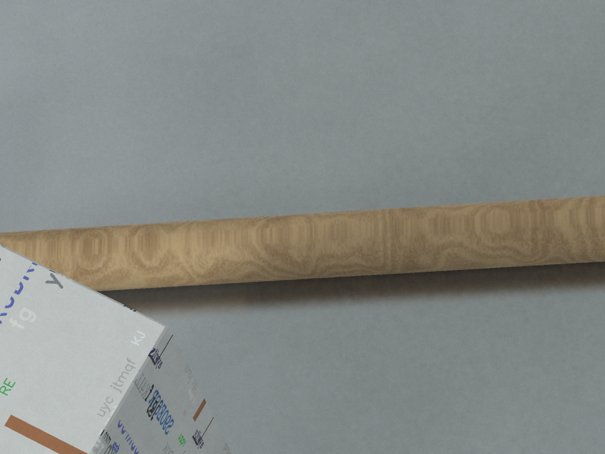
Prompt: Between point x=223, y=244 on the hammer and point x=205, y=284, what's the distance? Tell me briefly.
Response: roughly 21 mm

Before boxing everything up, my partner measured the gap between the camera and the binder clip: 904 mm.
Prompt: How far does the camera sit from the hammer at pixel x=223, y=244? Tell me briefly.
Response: 1052 mm.

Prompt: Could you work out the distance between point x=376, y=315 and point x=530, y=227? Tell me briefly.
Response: Close to 70 mm.

